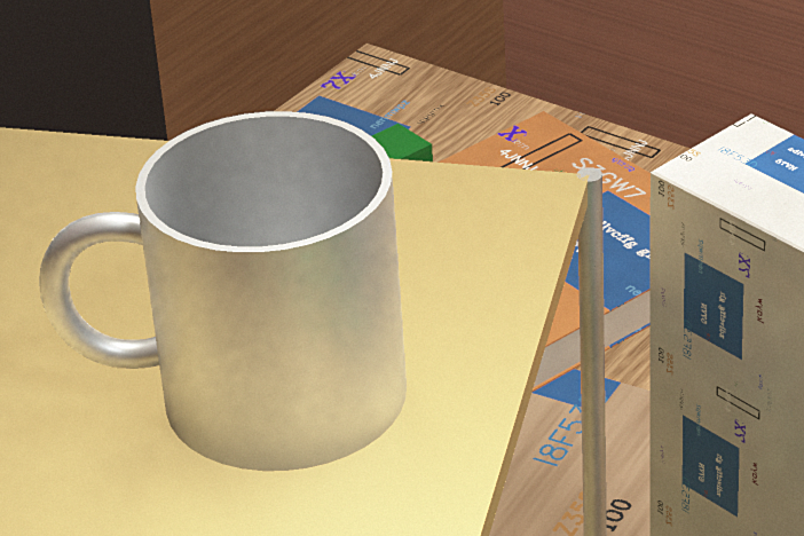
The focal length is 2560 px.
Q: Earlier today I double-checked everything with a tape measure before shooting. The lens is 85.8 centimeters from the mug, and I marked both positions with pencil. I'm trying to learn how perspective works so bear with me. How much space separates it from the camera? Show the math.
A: Depth ≈ 85.8 cm, as given
So the depth is 85.8 cm.
